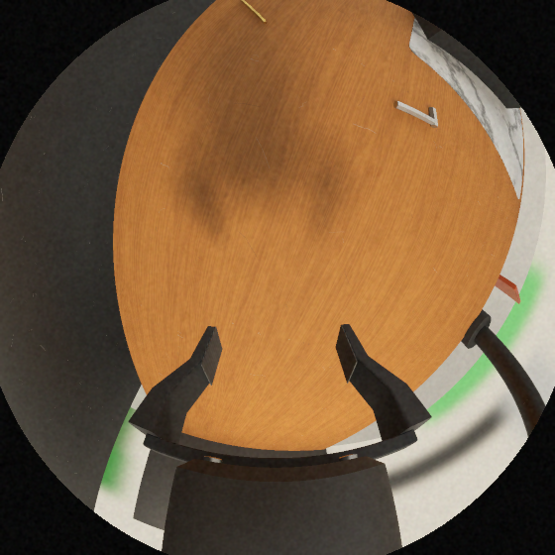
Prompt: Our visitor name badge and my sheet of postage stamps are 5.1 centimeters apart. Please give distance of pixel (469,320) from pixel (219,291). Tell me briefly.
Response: Somewhere around 44.6 centimeters.

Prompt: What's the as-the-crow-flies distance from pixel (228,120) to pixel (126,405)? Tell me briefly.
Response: Close to 80.3 centimeters.

